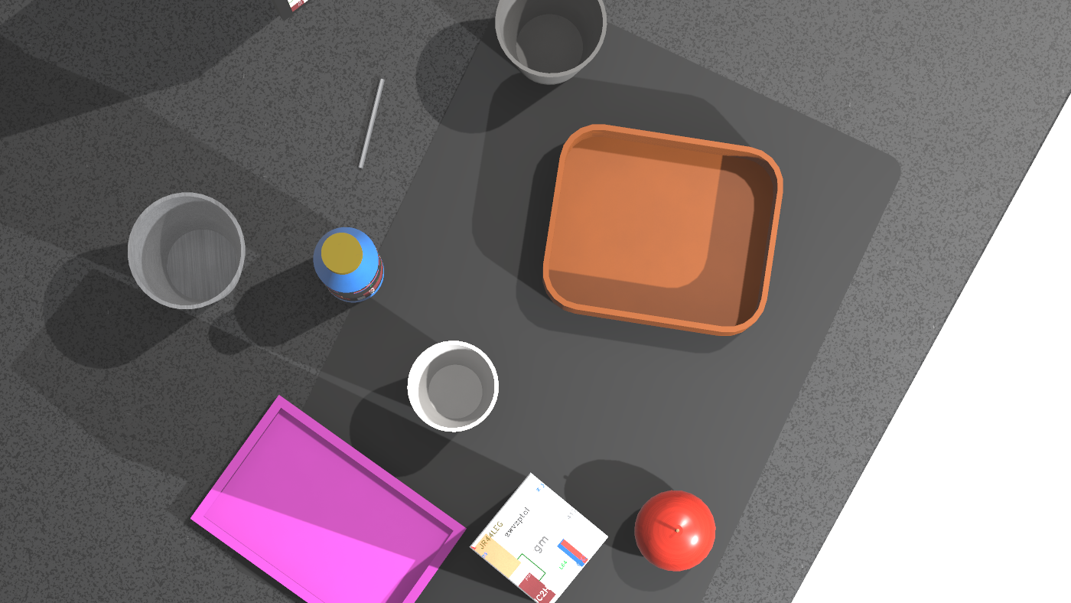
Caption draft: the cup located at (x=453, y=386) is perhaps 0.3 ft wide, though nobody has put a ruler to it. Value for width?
0.2 ft

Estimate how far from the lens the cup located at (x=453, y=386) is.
7.3 ft

